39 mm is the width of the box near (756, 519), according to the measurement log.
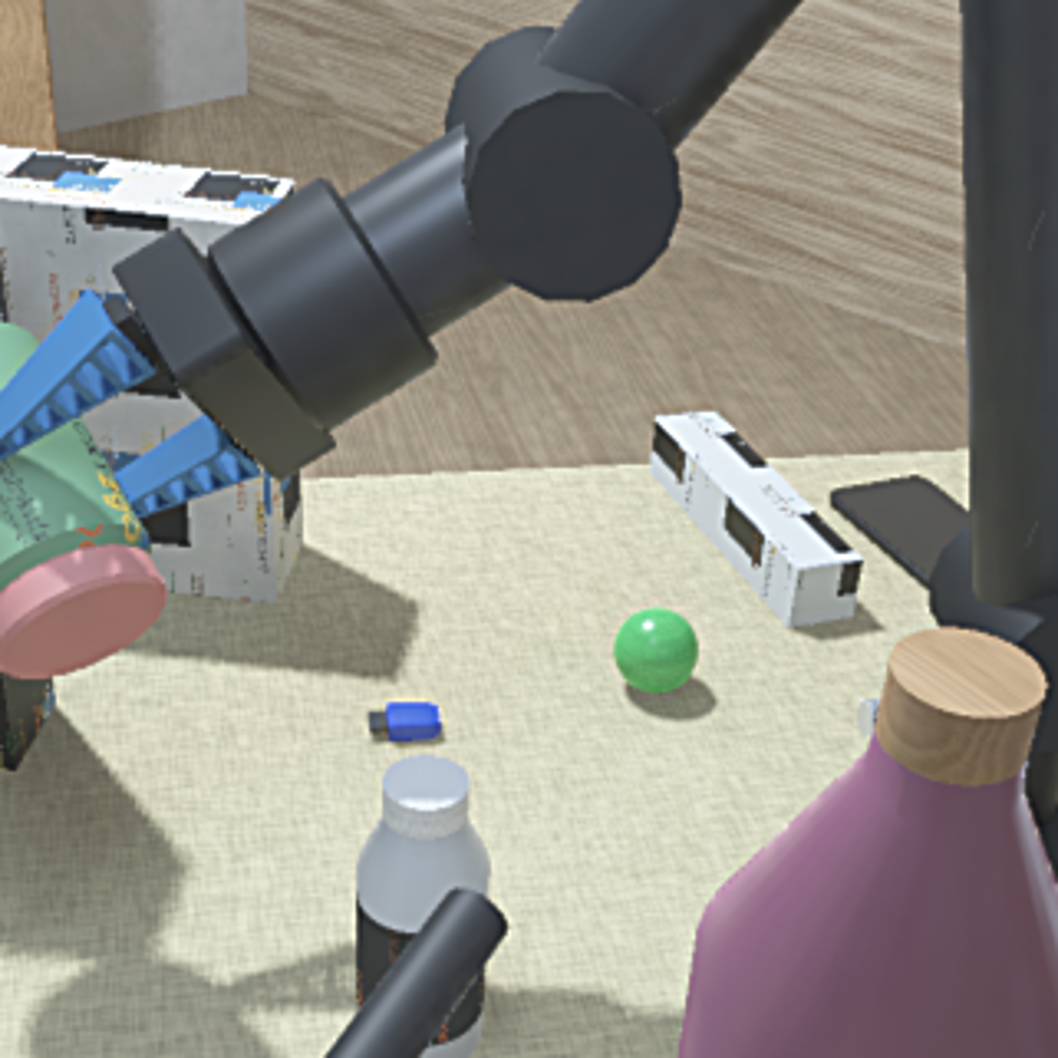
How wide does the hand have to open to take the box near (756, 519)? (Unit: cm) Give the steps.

Actual span ≈ 3.9 cm (given)
No estimate is needed, so the answer is 3.9 cm.
